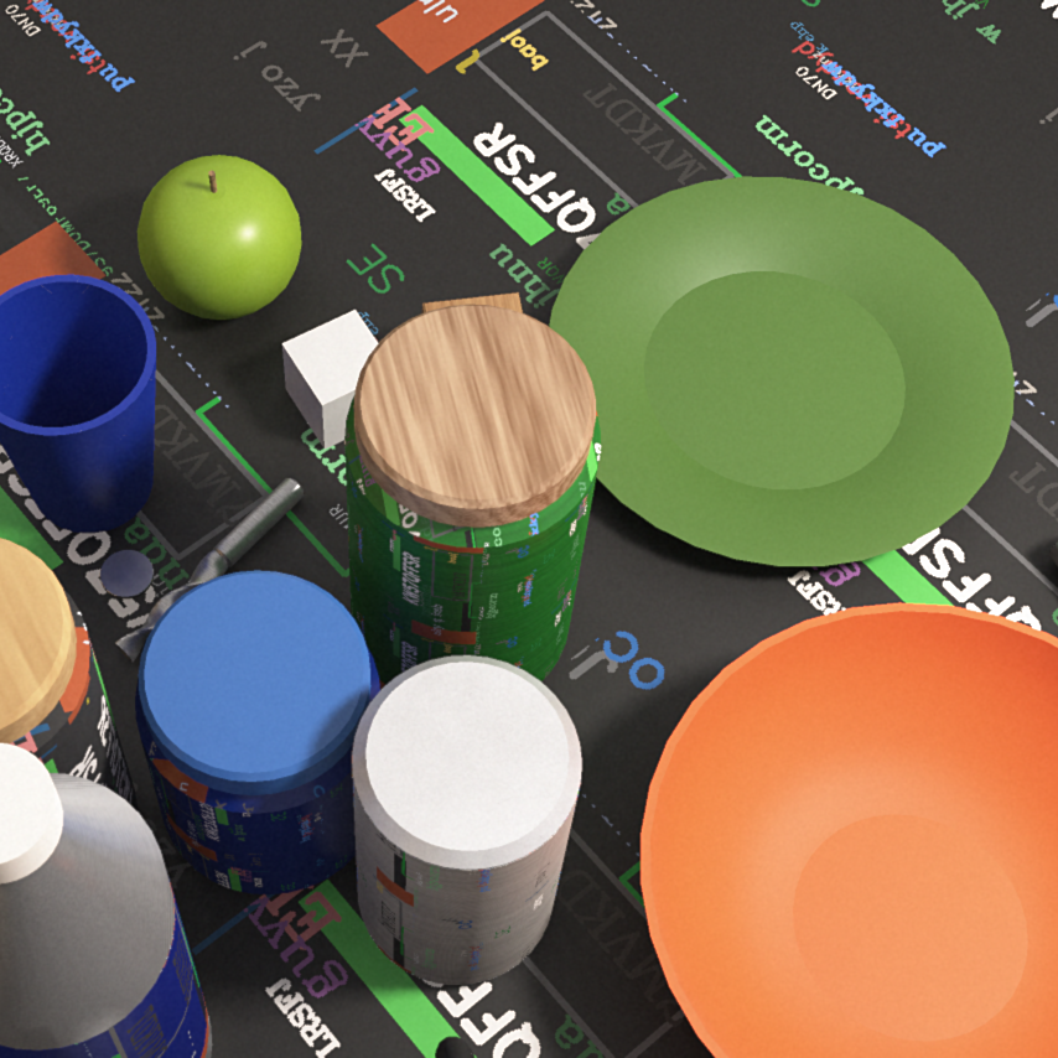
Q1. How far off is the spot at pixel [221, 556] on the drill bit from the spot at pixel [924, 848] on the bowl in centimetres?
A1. 27

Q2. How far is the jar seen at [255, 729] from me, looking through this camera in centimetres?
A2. 60

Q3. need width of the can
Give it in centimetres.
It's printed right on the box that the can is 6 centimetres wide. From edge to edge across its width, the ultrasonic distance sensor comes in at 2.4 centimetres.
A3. 6

